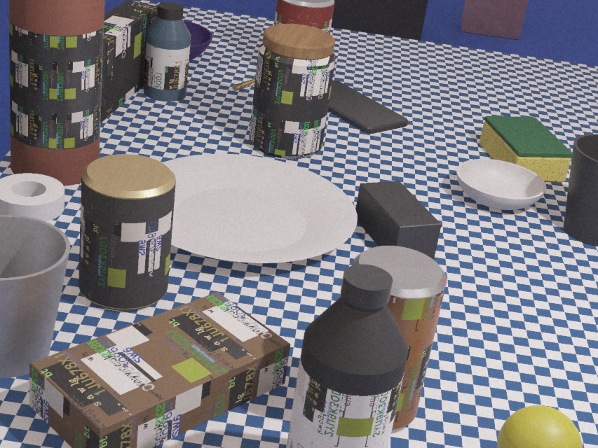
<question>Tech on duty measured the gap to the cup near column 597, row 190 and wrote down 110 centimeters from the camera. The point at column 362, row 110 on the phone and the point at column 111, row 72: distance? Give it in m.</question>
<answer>approximately 0.344 m</answer>
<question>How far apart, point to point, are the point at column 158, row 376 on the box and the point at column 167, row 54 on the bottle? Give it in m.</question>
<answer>approximately 0.649 m</answer>
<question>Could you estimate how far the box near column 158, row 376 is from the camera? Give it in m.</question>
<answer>approximately 0.767 m</answer>
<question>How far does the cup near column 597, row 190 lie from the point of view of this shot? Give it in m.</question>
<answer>1.1 m</answer>
